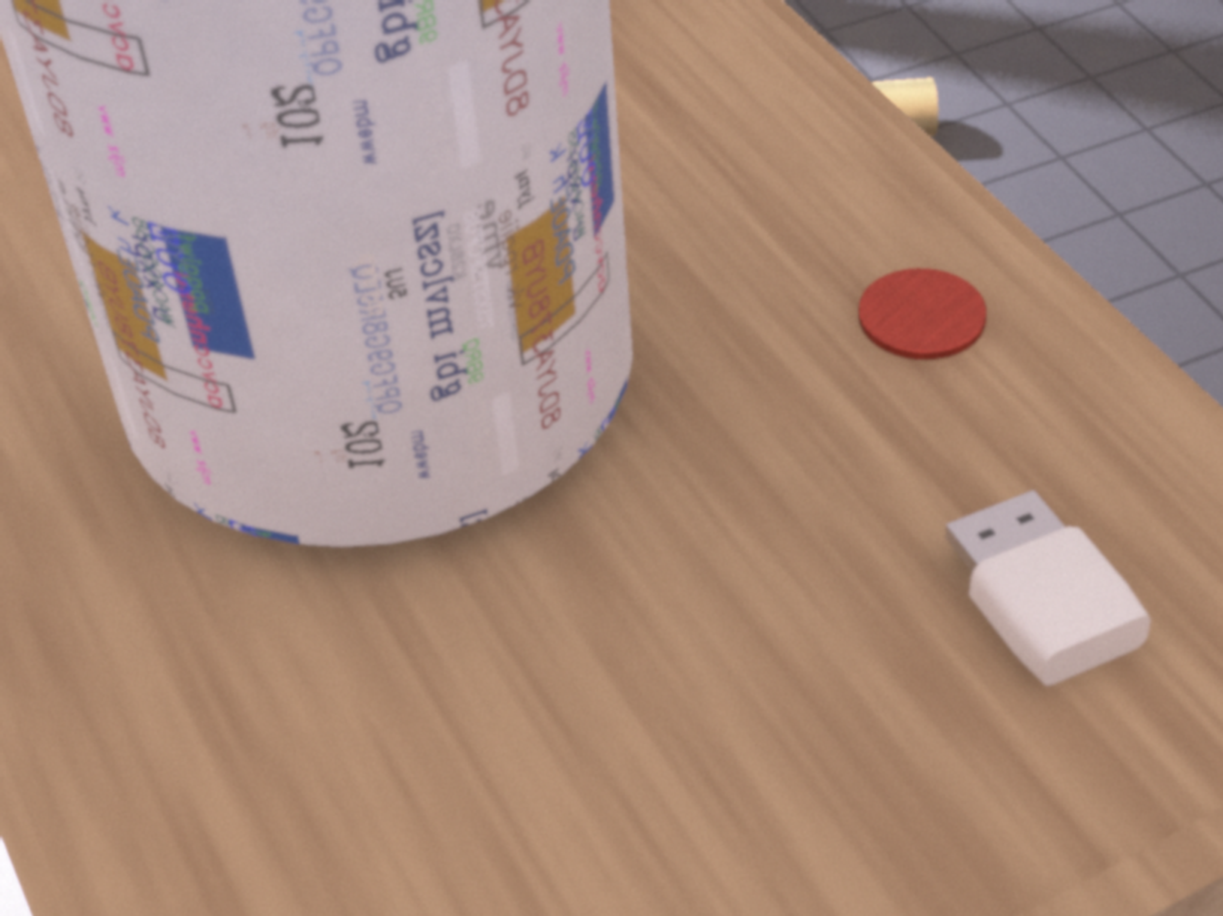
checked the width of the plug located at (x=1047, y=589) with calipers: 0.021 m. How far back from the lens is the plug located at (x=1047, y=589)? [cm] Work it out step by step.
Physical span: about 2.1 cm (your figure)
Edge pixels: (992, 624), (1093, 545)
Span in the image = sqrt((1093 - 992)^2 + (624 - 545)^2) = 128 px
Focal length: about 2080 px
Distance = focal length * physical span / span in the image = 2080 * 2.1 / 128 = 34.1 cm
